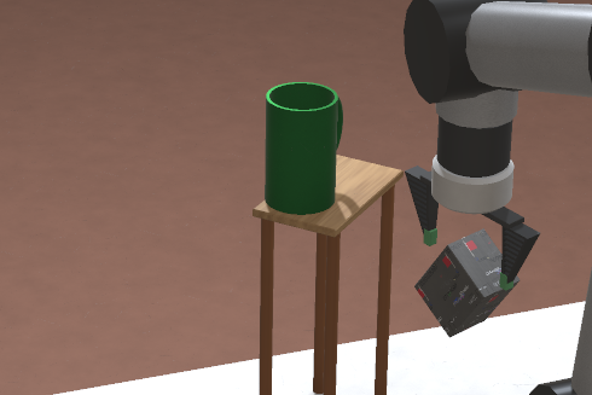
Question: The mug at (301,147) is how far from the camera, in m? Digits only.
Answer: 2.05

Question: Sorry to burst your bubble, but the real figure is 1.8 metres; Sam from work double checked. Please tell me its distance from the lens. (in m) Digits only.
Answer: 1.8

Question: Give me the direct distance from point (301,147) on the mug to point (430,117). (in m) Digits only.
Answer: 2.53

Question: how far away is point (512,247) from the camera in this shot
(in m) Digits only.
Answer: 1.9

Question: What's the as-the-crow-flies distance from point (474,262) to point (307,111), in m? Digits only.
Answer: 0.25

